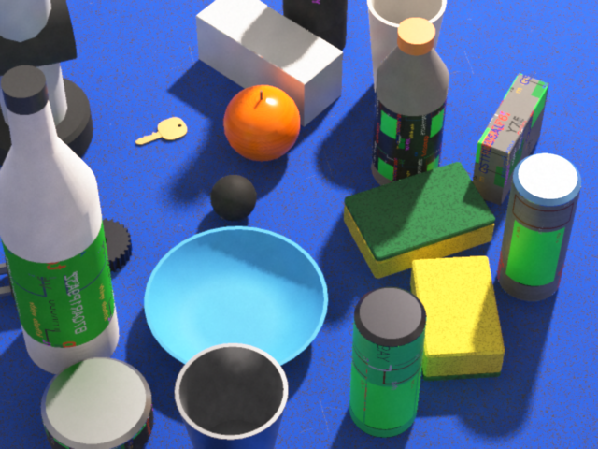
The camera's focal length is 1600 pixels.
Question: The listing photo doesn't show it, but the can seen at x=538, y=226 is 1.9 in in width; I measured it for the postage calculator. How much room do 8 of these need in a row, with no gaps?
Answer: That would be 15.2 in.

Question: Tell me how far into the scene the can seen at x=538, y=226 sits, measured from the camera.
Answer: 45.4 in.

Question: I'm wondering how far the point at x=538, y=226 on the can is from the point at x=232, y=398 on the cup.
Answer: It comes to 9.9 in.

